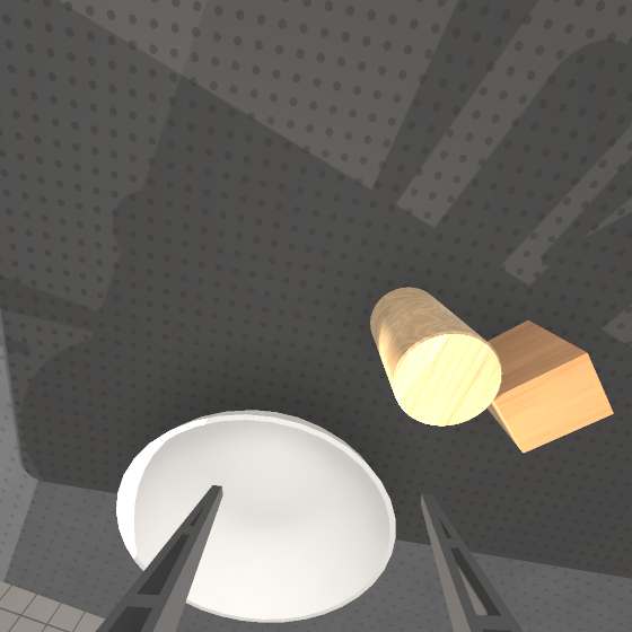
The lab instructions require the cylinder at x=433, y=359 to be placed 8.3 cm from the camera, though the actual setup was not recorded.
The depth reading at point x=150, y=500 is 18.4 cm.
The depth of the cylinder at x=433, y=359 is 10.6 cm.
